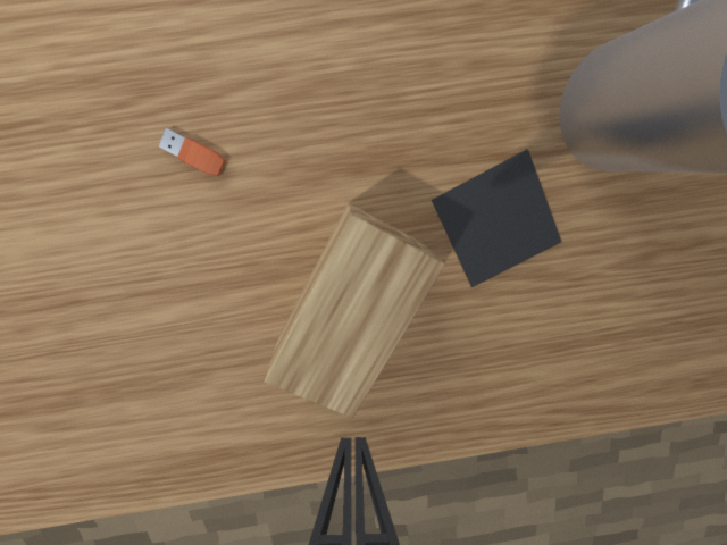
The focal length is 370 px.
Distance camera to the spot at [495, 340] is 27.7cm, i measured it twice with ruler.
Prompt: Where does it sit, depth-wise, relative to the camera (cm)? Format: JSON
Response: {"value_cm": 27.7}

